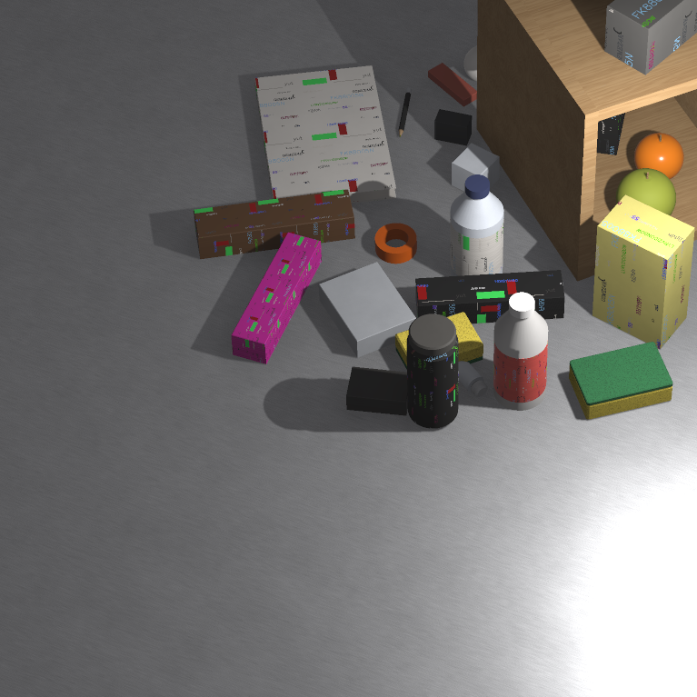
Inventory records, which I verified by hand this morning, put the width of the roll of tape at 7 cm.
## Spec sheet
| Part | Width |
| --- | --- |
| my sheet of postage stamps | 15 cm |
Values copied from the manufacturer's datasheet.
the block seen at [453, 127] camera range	493 cm
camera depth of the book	493 cm
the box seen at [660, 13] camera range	445 cm
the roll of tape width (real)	7 cm
